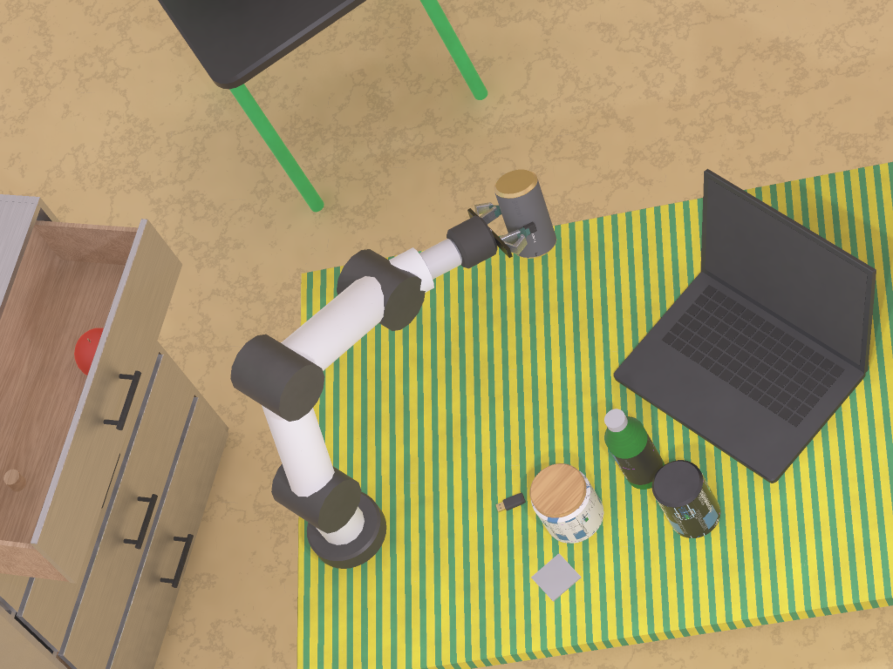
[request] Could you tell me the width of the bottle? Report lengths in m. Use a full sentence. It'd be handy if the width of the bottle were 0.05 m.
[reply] The physical width of the bottle comes out to 0.06 m.
